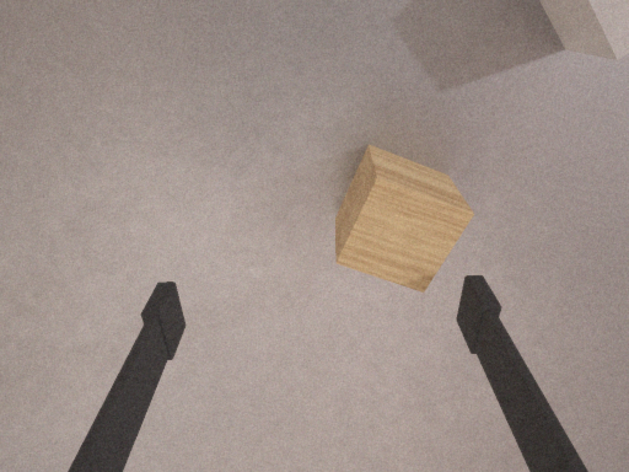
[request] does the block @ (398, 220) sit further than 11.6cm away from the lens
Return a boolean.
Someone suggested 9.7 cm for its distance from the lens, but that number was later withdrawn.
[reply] true
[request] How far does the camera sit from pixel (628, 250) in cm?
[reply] 19.1
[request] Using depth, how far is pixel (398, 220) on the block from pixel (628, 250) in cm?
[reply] 12.6
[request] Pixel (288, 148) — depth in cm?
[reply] 17.3
